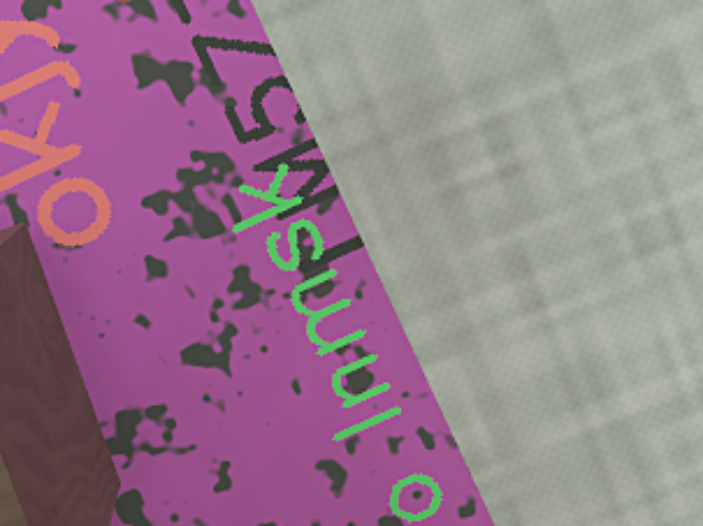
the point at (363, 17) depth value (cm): 13.7
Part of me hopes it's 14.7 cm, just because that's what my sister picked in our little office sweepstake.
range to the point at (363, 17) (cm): 13.7
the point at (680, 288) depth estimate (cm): 15
